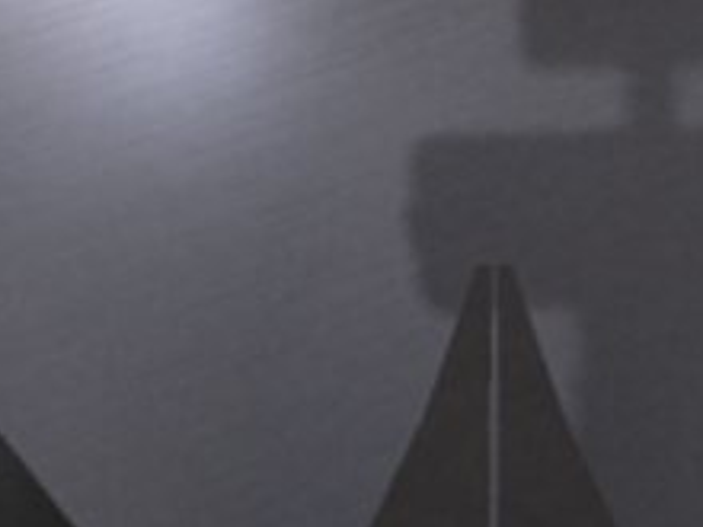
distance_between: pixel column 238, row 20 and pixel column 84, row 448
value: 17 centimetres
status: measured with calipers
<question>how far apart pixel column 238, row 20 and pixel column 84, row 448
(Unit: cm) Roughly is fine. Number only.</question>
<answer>17</answer>
